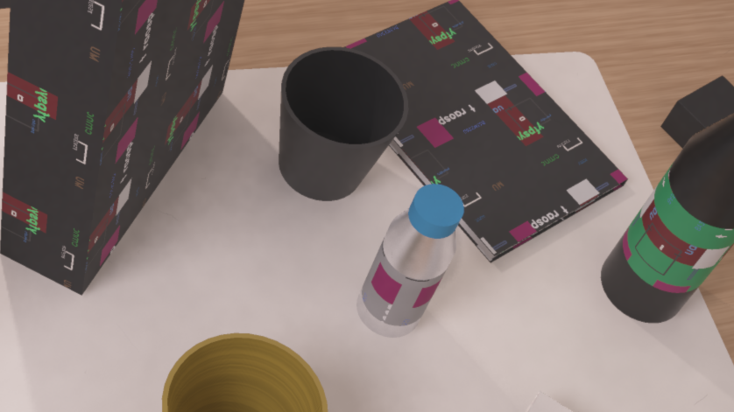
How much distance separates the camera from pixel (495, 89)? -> Approximately 1.006 meters.
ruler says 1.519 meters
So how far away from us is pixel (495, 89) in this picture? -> Using the given value, 1.519 meters.
